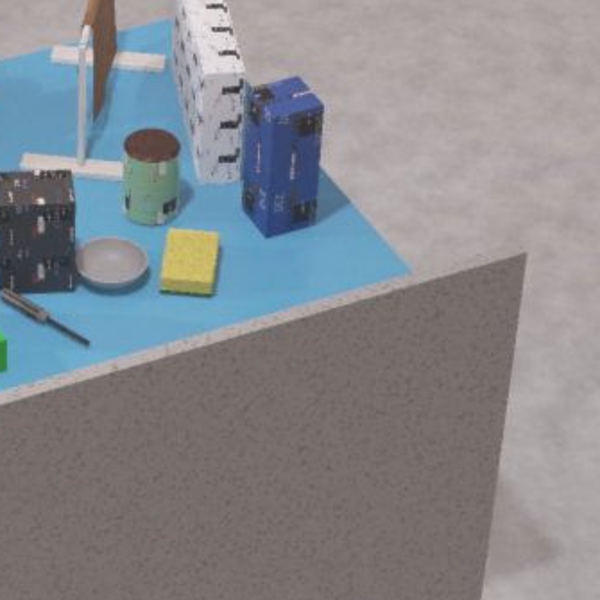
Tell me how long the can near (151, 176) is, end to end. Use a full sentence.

The overall length of the can near (151, 176) works out to 0.13 meters.

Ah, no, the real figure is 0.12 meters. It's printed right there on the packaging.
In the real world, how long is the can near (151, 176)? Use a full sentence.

Along its longest axis, the can near (151, 176) measures 0.12 meters.

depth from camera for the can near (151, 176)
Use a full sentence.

Measured from the camera, the can near (151, 176) is 3.49 meters away.

